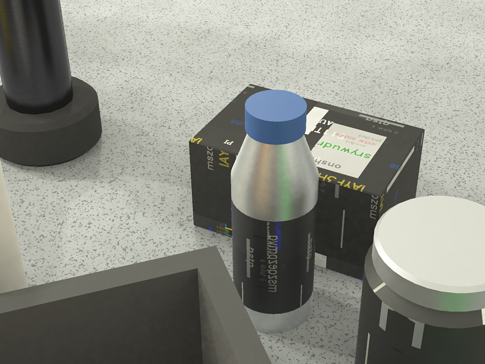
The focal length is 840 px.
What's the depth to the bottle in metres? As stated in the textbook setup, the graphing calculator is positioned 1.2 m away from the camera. Somewhere near 0.416 m.
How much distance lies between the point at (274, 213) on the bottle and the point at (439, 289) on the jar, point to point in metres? It's about 0.099 m.
